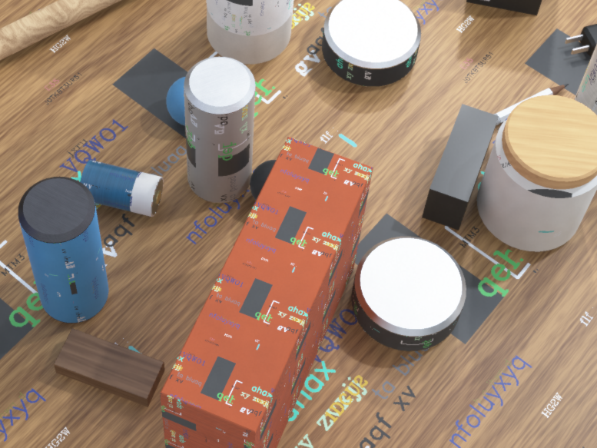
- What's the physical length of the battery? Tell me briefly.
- 2.6 inches end to end.
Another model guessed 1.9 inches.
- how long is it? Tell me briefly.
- Probably 2.6 inches.
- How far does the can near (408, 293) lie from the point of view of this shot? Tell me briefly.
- Close to 36.5 inches.
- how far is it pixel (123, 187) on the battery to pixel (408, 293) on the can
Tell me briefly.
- Around 9.4 inches.
